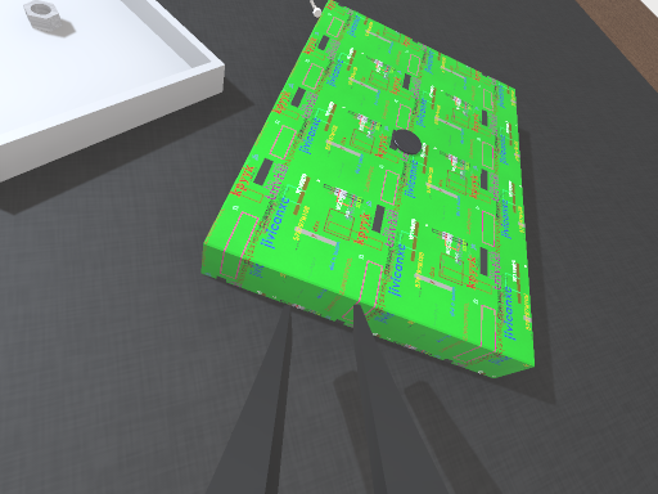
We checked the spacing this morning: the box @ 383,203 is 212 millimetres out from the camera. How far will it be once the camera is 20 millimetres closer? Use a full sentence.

That would be 192 millimetres.

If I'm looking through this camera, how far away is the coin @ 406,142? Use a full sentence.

The distance between the lens and the coin @ 406,142 is 241 millimetres.

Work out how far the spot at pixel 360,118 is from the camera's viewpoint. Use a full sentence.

In camera coordinates, the spot at pixel 360,118 has a depth of 241 millimetres.

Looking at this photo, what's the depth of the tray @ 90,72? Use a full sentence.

The tray @ 90,72 is at a depth of 230 millimetres.

